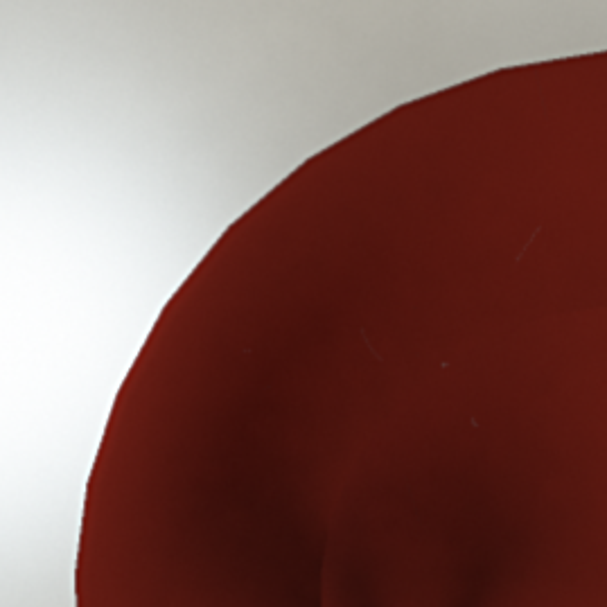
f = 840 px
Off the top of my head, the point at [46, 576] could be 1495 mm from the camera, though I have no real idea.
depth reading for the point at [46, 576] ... 177 mm
